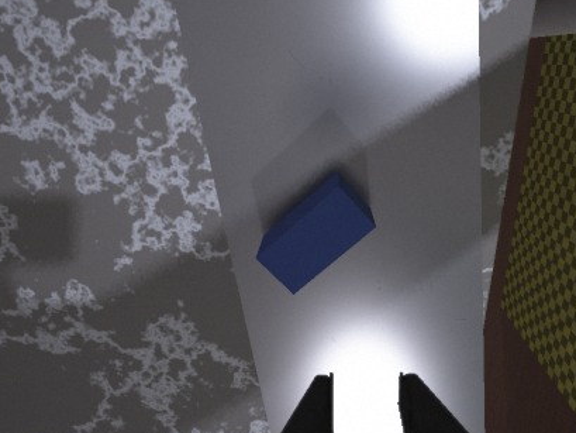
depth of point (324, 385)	12cm.
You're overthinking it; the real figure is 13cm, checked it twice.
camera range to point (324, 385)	13cm.
